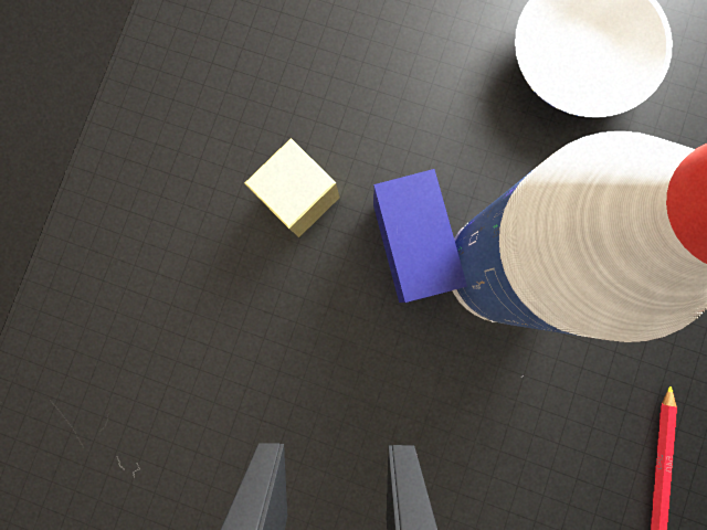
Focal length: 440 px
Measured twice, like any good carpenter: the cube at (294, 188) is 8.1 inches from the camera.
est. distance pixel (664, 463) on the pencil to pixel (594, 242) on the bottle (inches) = 6.9
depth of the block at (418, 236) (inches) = 7.5
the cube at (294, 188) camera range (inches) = 8.1
